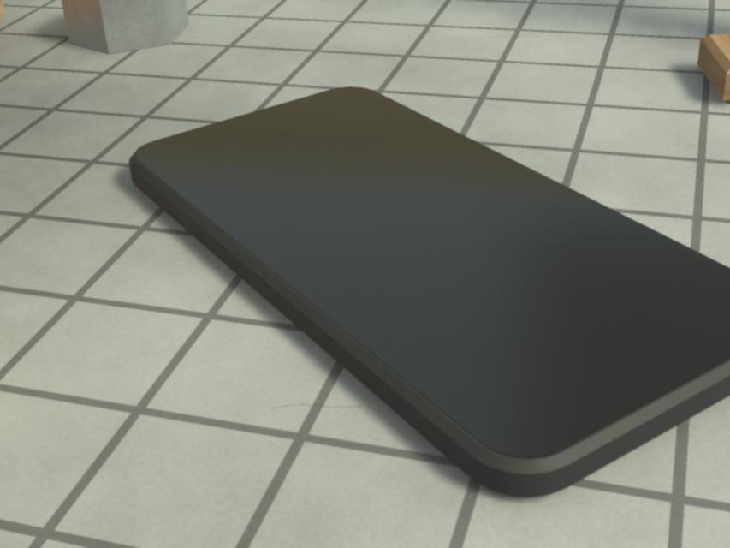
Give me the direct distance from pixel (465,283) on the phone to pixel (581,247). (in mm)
29 mm.
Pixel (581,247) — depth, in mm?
221 mm.
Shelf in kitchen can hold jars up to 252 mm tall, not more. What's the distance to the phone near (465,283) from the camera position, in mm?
211 mm.
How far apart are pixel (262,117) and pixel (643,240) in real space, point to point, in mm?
117 mm.
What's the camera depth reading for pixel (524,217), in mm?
233 mm.
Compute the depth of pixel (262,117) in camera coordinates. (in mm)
290 mm.
